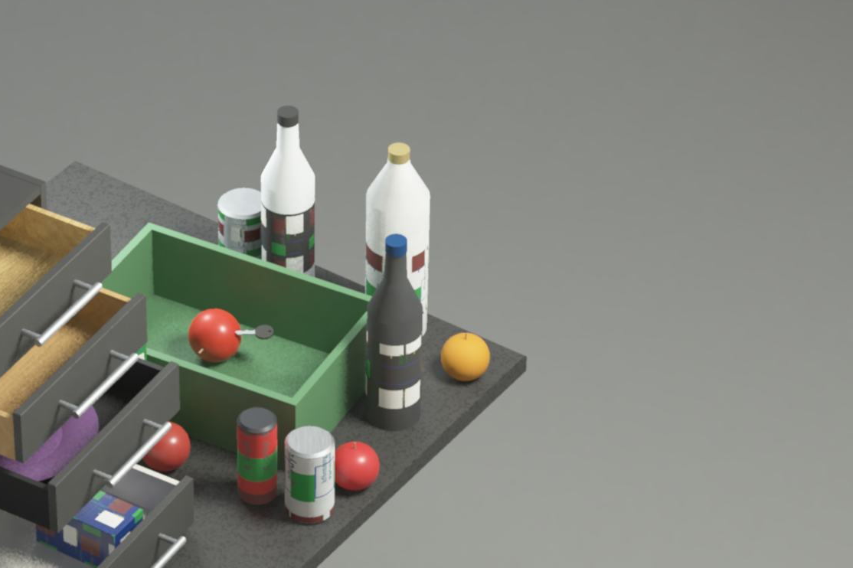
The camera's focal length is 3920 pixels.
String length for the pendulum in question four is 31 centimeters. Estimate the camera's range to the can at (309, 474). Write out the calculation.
Real size ≈ 6.5 cm
Edges: (285, 474), (334, 474)
Size in pixels = 334 − 285 = 49 px
Depth = focal length × real size / size in pixels = 3920 × 6.5 / 49 = 520.0 cm
